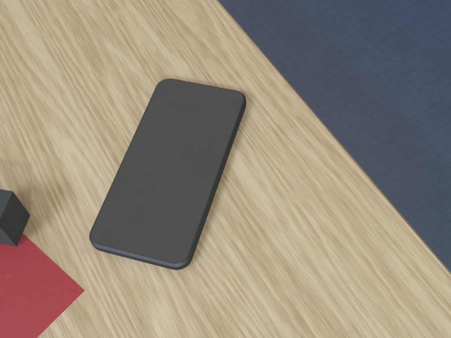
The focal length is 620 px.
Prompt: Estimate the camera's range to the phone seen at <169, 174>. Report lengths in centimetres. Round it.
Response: 42 cm.

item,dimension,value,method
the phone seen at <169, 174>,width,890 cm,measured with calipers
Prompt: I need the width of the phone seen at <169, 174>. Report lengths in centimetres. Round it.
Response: That 890 cm doesn't fit this picture. I'd estimate 7 cm.

